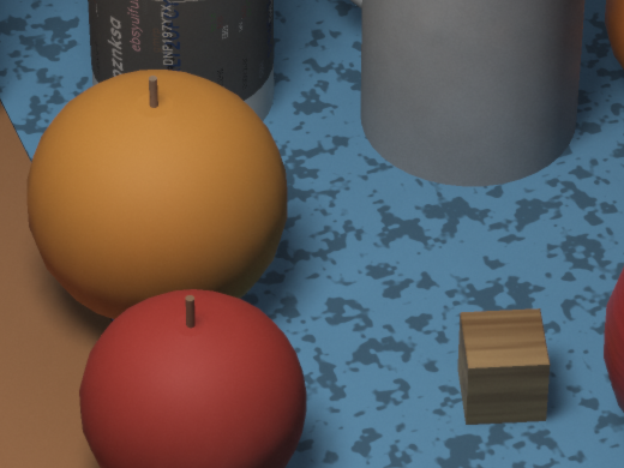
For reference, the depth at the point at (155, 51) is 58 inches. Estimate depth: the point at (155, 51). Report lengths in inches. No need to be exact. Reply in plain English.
It's 58 inches away.
